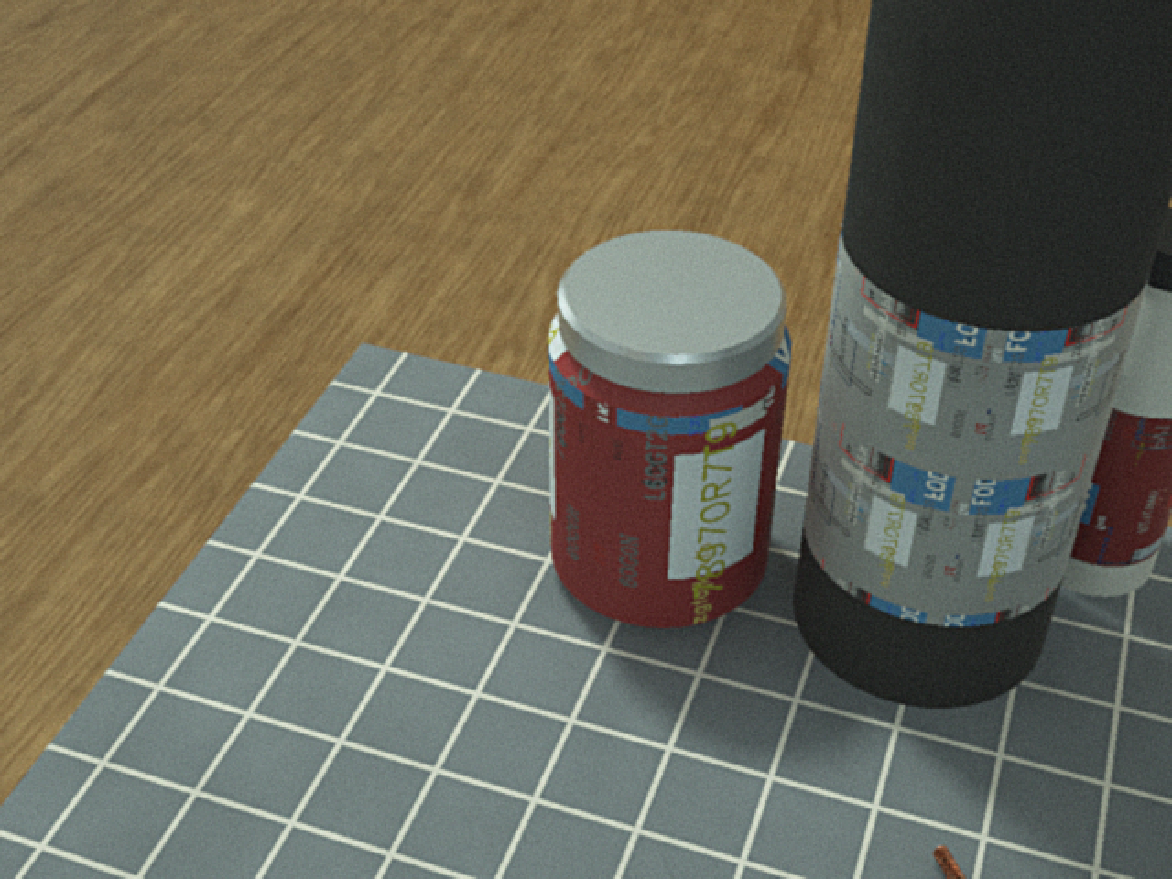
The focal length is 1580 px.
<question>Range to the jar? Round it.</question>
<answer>49 centimetres</answer>
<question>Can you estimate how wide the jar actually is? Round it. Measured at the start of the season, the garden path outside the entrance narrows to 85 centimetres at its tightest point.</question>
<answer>8 centimetres</answer>
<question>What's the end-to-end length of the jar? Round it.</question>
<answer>13 centimetres</answer>
